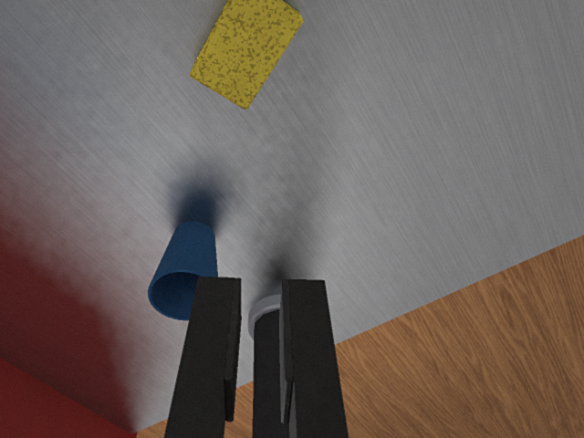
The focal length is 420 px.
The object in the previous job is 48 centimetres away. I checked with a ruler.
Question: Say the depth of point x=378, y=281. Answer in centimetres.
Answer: Depth: 54.6 centimetres.

